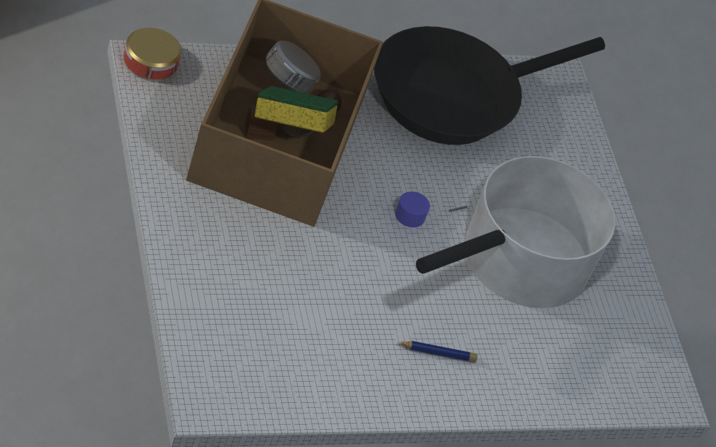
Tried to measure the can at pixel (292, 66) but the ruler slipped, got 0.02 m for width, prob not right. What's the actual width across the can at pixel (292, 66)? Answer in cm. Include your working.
Depth ≈ 321.2 cm
Opposite edges: (271, 48), (314, 85)
Span in the image = √((314 − 271)² + (85 − 48)²) = 57 px
Focal length ≈ 2150 px
Real span = depth × span in the image / focal length = 321.2 × 57 / 2150 = 8.5 cm
